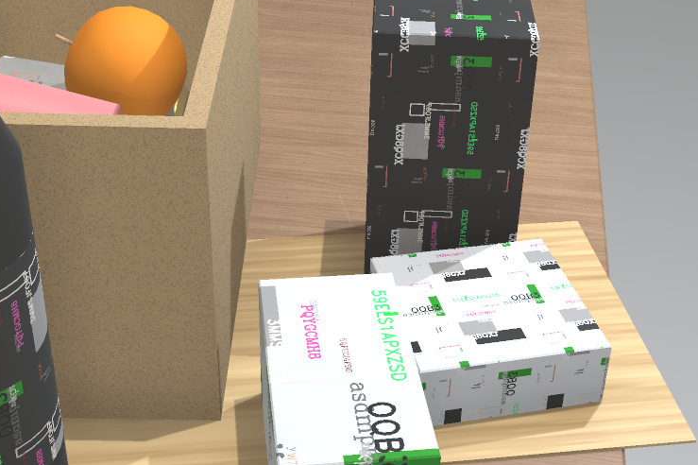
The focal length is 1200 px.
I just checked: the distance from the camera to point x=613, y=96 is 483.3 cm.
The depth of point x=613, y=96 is 483.3 cm.
